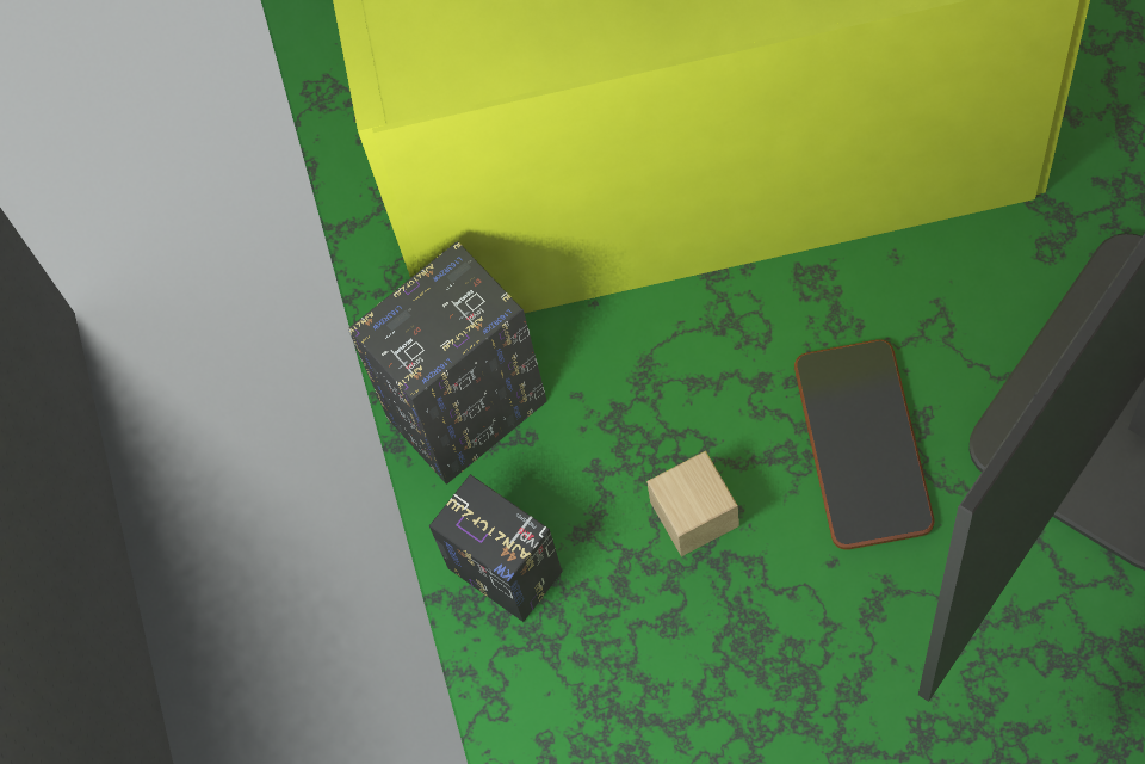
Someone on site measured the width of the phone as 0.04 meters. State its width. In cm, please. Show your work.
Physical size ≈ 4.0 cm (given)
Answer: 4.0 cm
